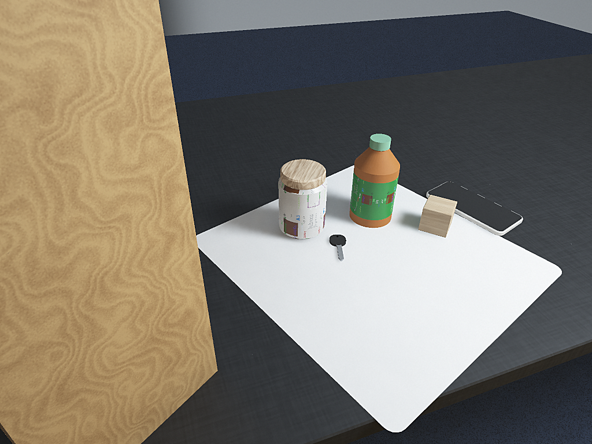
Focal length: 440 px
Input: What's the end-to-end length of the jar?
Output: approx. 11.7 cm
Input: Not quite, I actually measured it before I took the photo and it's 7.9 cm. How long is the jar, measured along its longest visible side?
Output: 7.9 cm
